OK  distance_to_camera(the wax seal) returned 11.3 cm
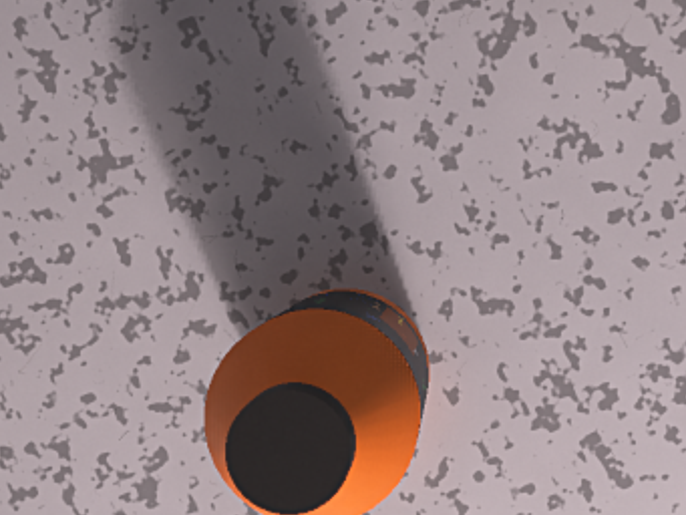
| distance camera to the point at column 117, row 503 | 45.3 cm. |
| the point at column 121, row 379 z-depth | 45.1 cm. |
